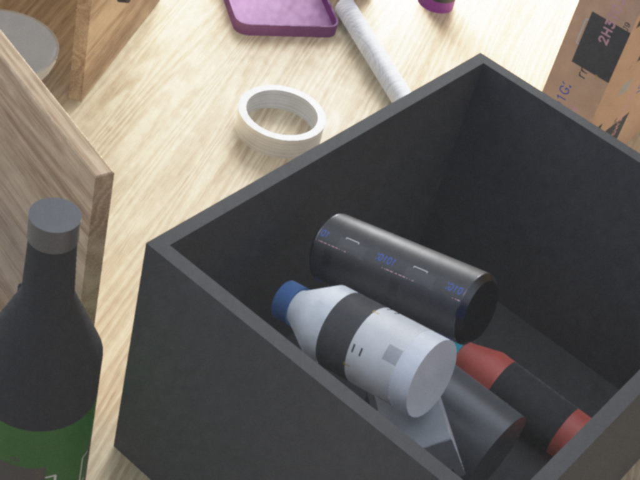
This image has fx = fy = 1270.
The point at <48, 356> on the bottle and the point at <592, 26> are 679 millimeters apart.
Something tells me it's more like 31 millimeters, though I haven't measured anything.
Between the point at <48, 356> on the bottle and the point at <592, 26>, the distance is 679 millimeters.
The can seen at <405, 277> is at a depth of 873 millimeters.
